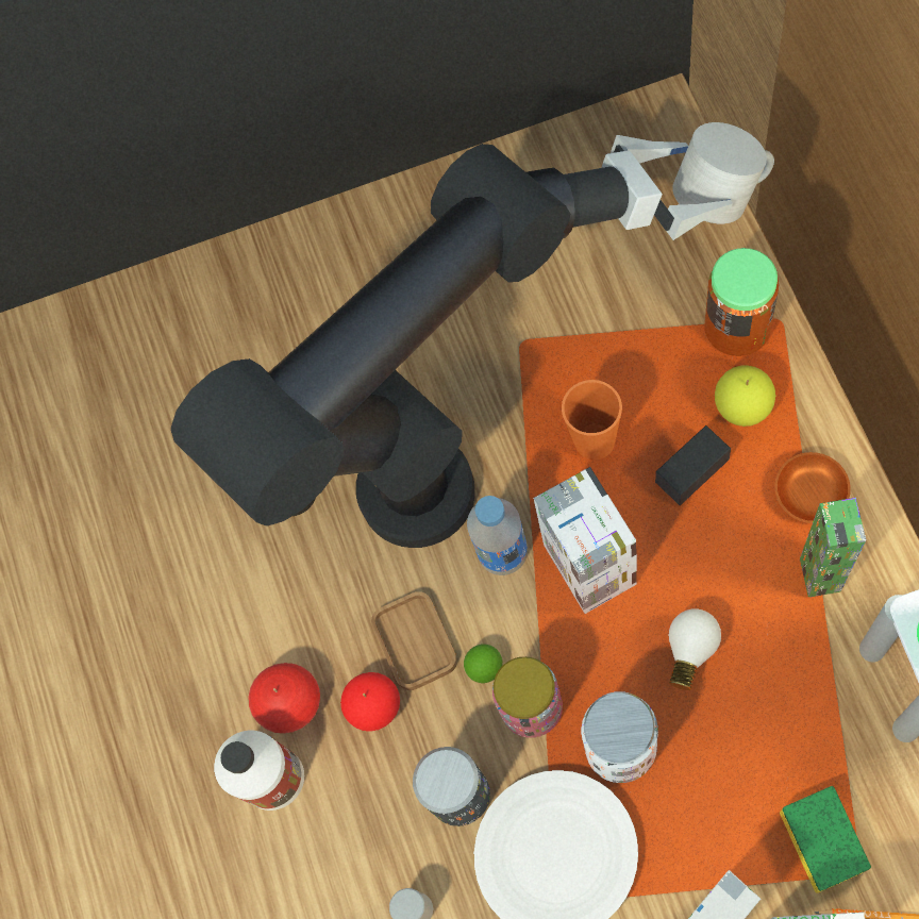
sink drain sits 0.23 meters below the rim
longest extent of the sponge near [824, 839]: 0.09 meters
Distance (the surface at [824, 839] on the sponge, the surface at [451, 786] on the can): 0.39 meters
